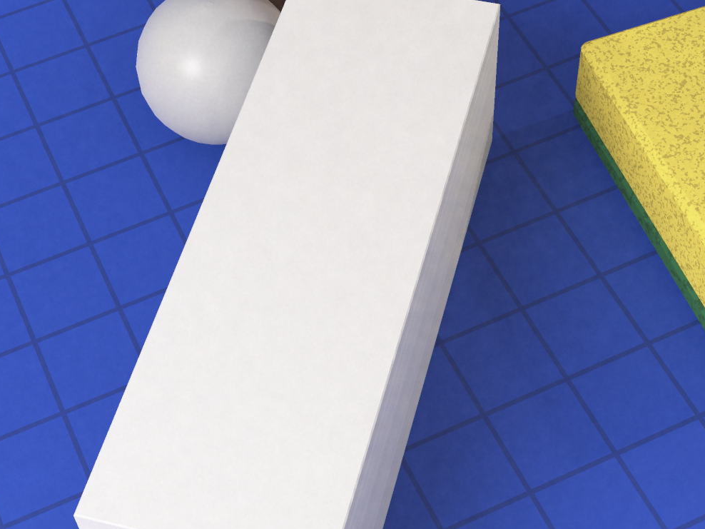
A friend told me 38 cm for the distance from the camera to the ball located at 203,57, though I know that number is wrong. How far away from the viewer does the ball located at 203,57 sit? 37.1 cm.
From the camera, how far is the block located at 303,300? 31.1 cm.
